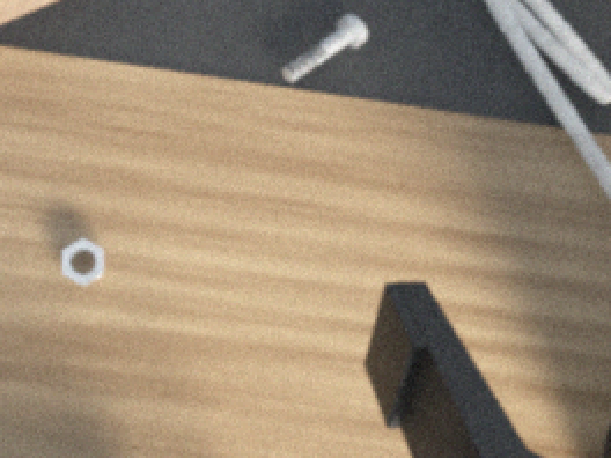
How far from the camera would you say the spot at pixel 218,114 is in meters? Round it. 0.23 m
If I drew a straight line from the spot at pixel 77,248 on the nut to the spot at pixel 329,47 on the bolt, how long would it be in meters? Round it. 0.11 m
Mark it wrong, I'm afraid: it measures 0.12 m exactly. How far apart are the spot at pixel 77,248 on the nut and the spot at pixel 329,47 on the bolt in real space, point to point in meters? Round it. 0.12 m
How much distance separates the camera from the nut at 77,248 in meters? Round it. 0.22 m
